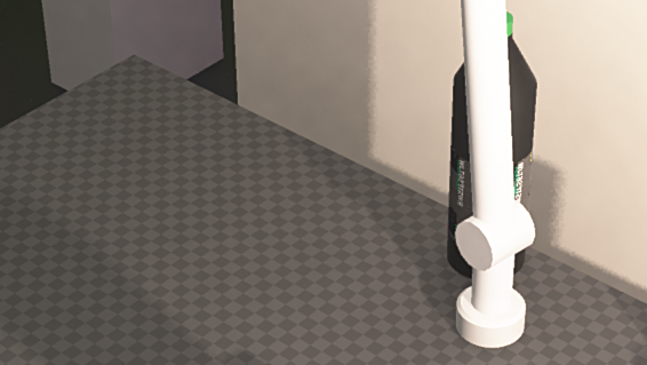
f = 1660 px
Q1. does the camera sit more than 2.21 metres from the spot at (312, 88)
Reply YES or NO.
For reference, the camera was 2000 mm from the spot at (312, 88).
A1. NO

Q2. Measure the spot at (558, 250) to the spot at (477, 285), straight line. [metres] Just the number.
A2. 0.39

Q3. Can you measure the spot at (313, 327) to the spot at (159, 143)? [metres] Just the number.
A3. 0.34

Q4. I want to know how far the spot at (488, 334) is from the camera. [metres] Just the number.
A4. 1.48

